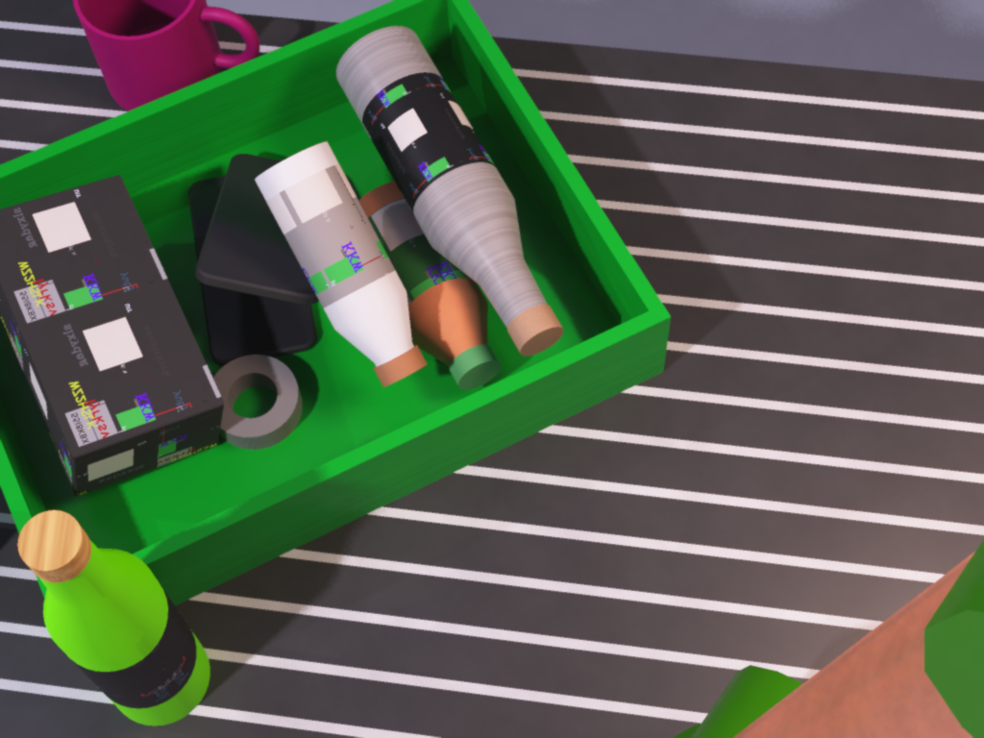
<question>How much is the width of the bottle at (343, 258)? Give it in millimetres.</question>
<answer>48 mm or so.</answer>
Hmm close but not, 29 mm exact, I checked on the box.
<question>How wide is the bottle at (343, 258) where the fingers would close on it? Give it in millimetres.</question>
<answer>The stated value is 29 mm.</answer>
